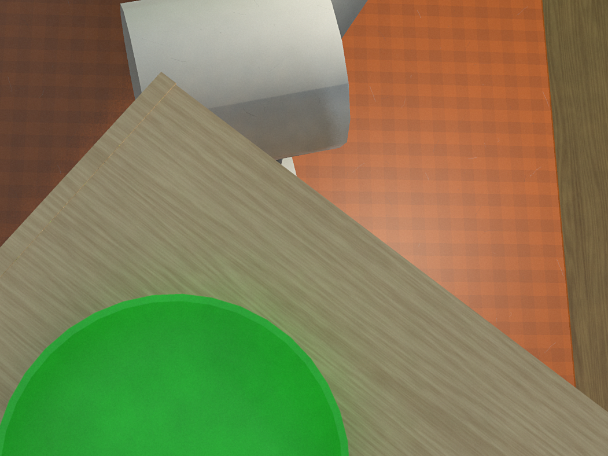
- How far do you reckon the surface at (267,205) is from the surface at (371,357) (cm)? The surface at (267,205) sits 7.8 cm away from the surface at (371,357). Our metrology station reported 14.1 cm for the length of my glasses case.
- 7.8cm
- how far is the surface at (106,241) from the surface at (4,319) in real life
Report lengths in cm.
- 5.2cm
